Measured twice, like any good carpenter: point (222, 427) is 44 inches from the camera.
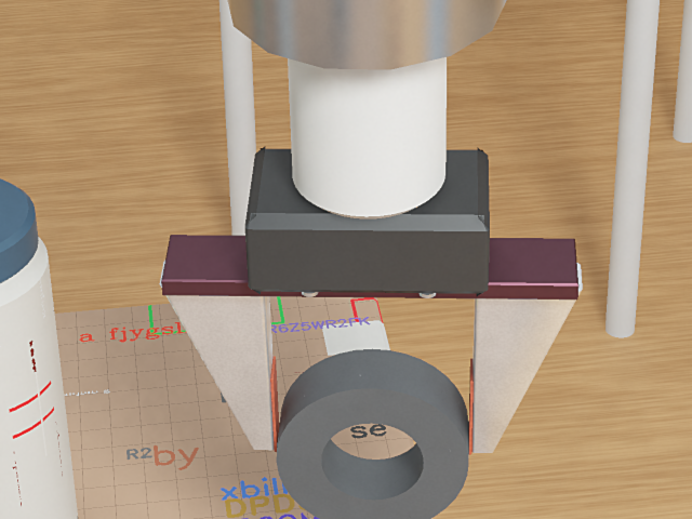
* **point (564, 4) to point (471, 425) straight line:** 106.4 inches
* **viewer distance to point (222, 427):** 44 inches
